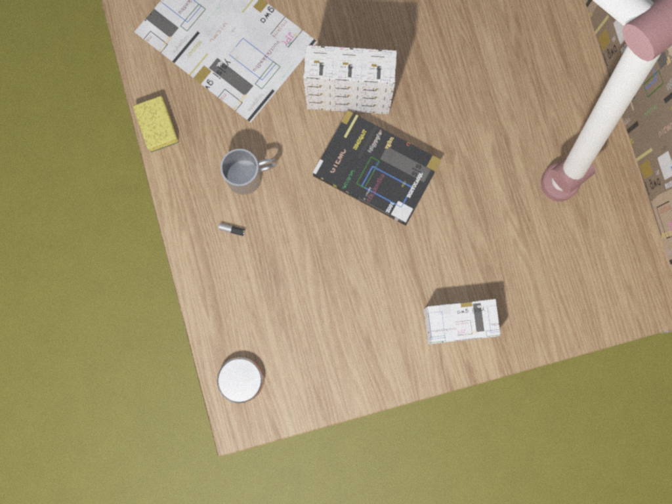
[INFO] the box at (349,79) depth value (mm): 1622
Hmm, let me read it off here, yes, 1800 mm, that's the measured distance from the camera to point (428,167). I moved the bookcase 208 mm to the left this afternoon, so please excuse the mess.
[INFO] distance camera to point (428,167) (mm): 1800
